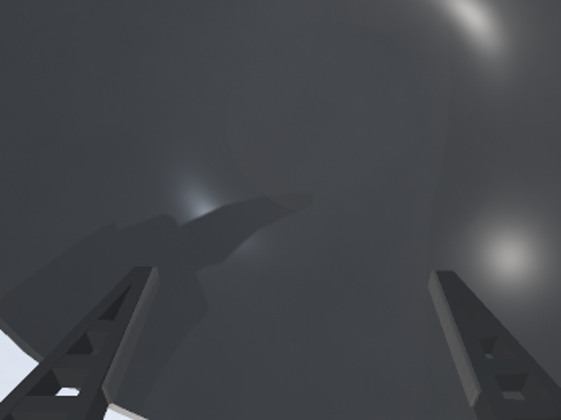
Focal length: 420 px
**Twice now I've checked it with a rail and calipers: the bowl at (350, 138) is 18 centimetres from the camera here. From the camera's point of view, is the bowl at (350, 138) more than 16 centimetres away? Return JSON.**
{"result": true}

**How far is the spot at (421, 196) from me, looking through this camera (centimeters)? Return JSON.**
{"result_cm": 19}

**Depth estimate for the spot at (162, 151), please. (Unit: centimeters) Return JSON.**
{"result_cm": 18}

